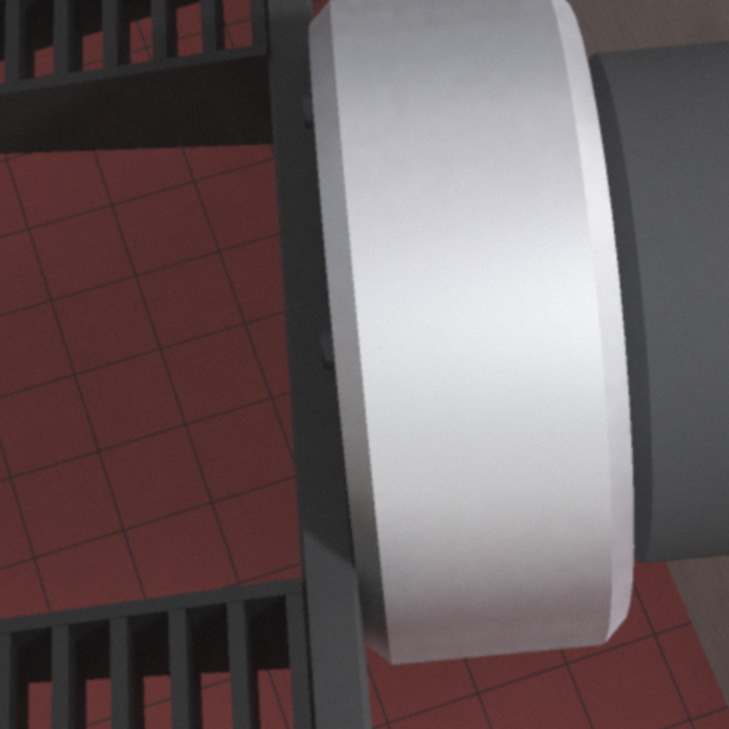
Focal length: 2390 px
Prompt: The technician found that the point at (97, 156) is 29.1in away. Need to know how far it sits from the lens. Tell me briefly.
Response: The answer is 29.1in.

